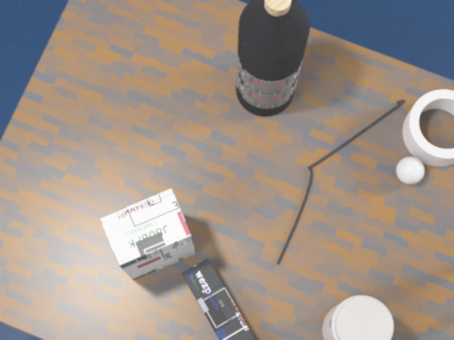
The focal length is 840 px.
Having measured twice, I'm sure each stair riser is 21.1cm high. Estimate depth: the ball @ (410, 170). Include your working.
Actual size: about 3.8 cm
Edge pixels: (396, 170), (423, 170)
Apparent size = 423 - 396 = 27 px
Depth = focal length * actual size / apparent size = 840 * 3.8 / 27 = 118.2 cm
